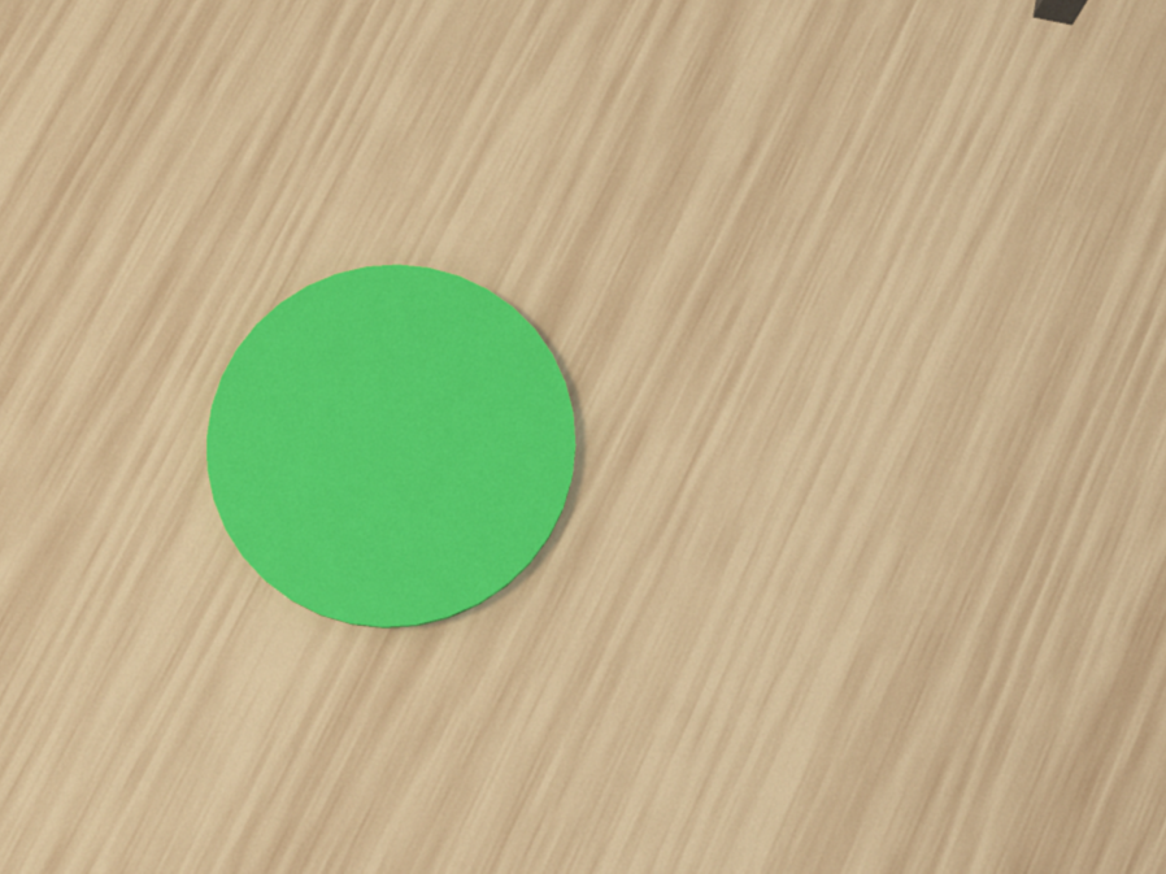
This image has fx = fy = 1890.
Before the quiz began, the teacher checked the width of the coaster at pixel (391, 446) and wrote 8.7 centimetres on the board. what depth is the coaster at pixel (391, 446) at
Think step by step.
Physical size = 8.7 cm (given)
Opposite edges: (229, 364), (554, 527)
Size in the image = sqrt((554 - 229)**2 + (527 - 364)**2) = 364 px
Depth = focal length * physical size / size in the image = 1890 * 8.7 / 364 = 45.2 cm
